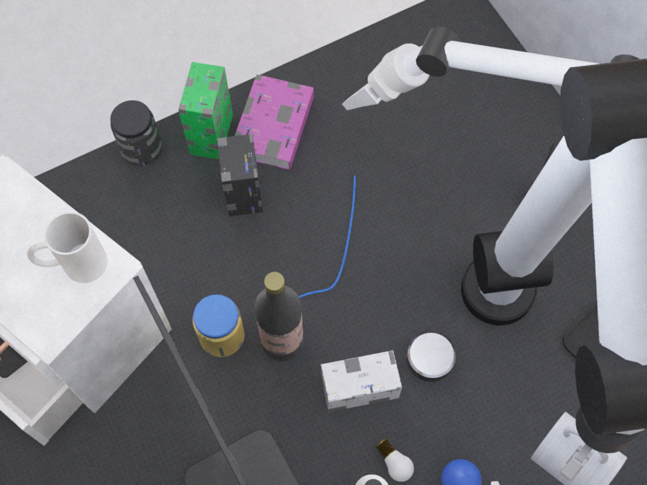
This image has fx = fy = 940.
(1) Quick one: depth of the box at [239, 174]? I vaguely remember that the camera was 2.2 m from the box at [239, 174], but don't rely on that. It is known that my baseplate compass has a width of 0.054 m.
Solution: 1.674 m
